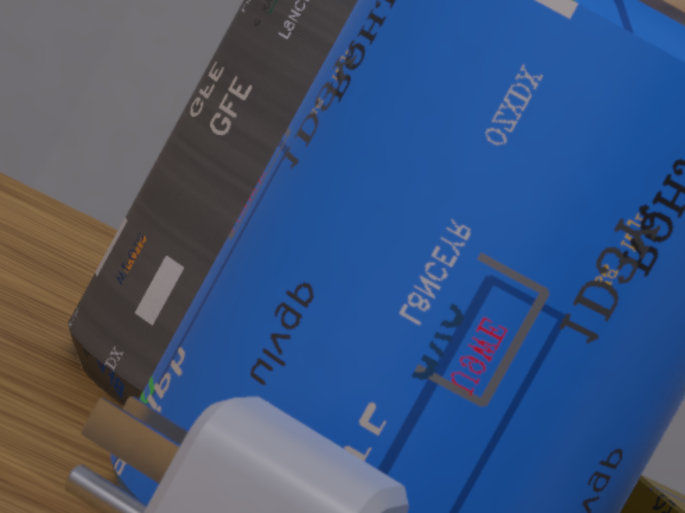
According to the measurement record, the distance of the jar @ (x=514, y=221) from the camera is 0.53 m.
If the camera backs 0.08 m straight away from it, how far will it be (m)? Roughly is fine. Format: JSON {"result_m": 0.61}
